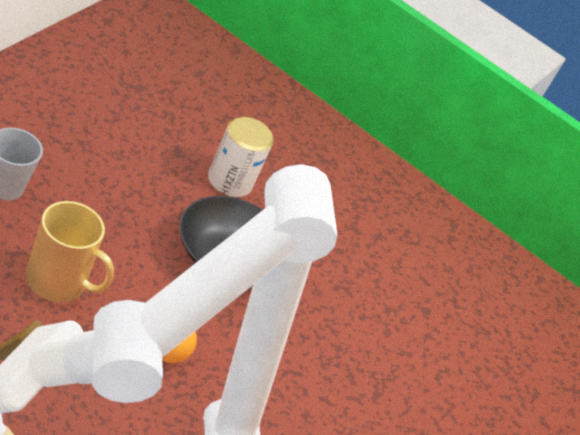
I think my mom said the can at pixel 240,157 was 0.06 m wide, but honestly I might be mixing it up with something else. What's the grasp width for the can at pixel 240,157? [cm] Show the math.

Distance from the camera: about 207.5 cm
Opposite edges: (218, 147), (261, 166)
Size in the image = sqrt((261 - 218)^2 + (166 - 147)^2) = 47 px
Focal length: about 1350 px
Actual size = distance from the camera * size in the image / focal length = 207.5 * 47 / 1350 = 7.2 cm
